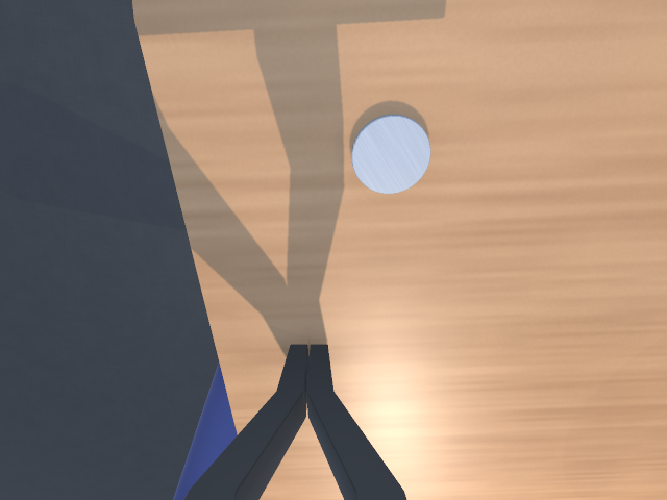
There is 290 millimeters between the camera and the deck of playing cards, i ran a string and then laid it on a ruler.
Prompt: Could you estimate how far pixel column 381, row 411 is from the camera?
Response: About 140 millimeters.

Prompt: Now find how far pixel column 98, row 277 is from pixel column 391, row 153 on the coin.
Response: About 1327 millimeters.

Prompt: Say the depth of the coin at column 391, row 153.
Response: About 92 millimeters.

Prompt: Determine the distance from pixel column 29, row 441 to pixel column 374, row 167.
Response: About 2087 millimeters.

